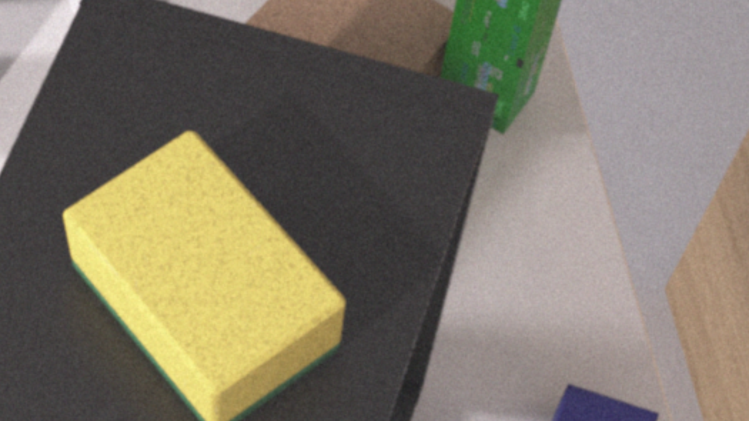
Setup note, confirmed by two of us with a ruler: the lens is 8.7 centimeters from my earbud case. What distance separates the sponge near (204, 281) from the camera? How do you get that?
Physical size: about 9.6 cm
Endpoints: (121, 176), (291, 383)
Size in pixels = sqrt((291 - 121)^2 + (383 - 176)^2) = 268 px
Focal length: about 1580 px
Distance = focal length * physical size / size in pixels = 1580 * 9.6 / 268 = 56.6 cm
